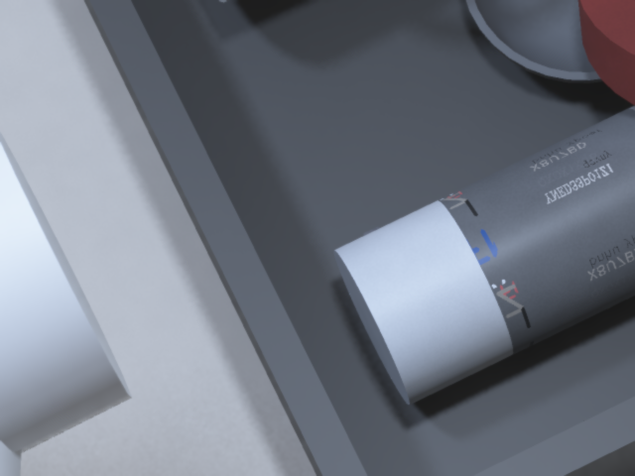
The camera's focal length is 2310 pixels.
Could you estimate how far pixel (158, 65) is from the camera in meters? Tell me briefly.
Estimated at 0.8 metres.
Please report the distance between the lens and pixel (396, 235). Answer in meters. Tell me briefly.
About 0.79 metres.
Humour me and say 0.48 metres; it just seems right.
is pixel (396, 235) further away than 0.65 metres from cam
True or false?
true
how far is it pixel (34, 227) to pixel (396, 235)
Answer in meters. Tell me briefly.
They're about 0.32 metres apart.
